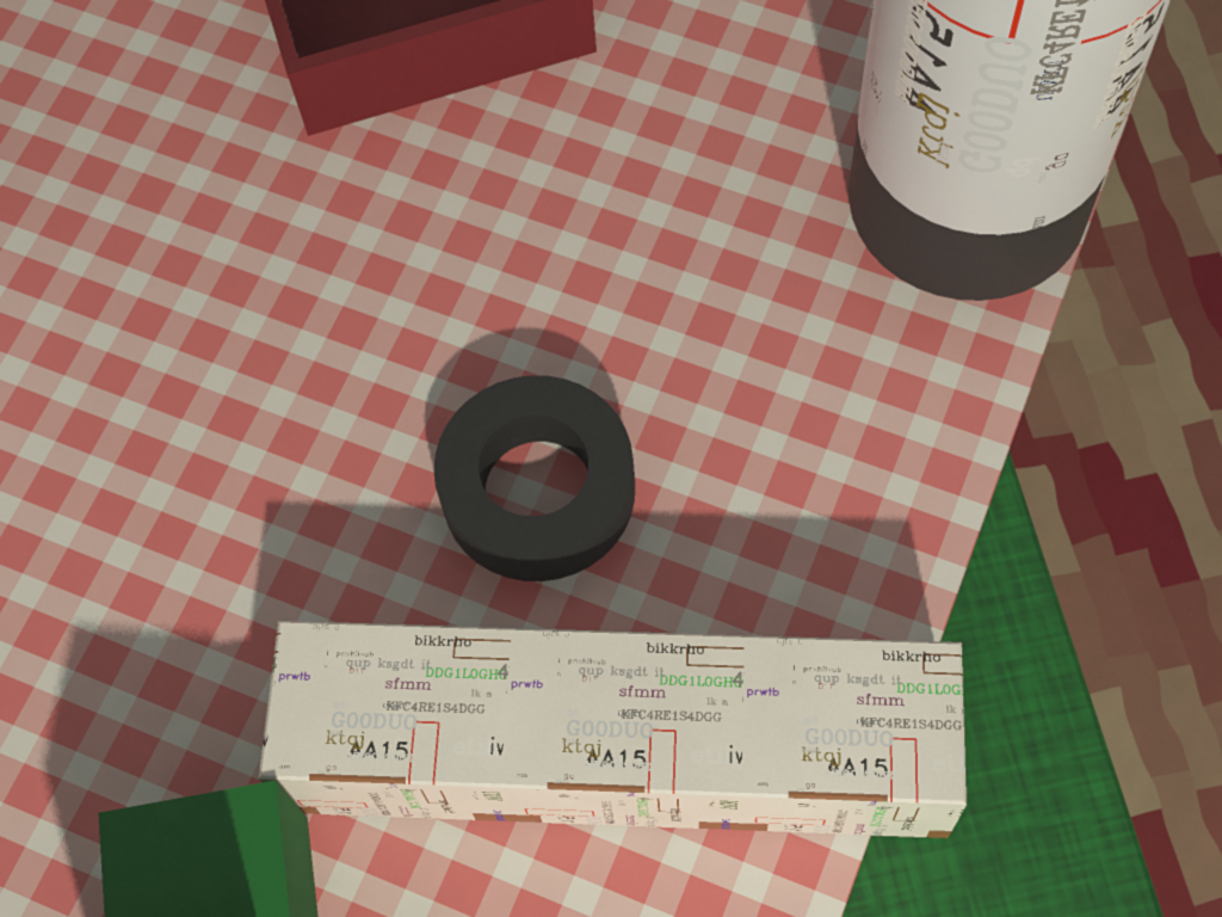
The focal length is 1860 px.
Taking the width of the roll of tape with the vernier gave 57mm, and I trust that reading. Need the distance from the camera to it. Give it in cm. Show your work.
Physical size: about 5.7 cm (your figure)
Edges: (443, 509), (630, 446)
Size in pixels = sqrt((630 - 443)^2 + (509 - 446)^2) = 197 px
Depth = focal length * physical size / size in pixels = 1860 * 5.7 / 197 = 53.8 cm
